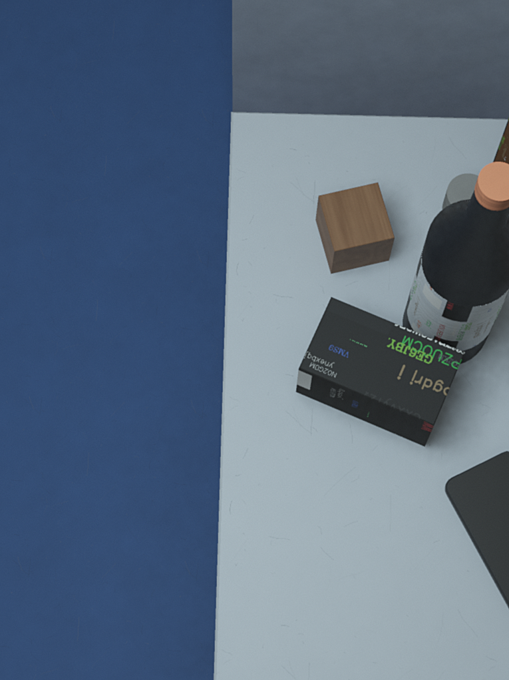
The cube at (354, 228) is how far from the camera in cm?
135.8
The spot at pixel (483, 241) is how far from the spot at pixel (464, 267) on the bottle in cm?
3.1
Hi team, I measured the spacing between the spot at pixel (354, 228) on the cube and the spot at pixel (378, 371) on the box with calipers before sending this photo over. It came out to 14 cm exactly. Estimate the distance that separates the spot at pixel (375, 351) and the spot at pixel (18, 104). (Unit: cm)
119.4
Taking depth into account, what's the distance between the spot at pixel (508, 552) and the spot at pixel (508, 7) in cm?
89.1
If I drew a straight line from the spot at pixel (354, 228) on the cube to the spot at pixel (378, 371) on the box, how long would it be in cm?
14
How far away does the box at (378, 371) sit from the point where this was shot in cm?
134
